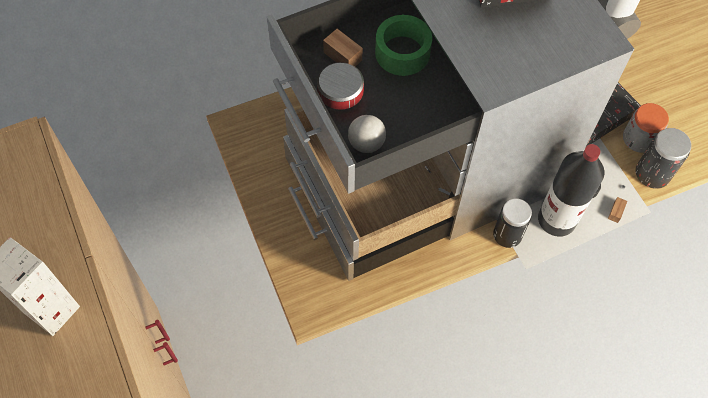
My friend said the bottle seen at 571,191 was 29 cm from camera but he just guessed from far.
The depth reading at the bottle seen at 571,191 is 174 cm.
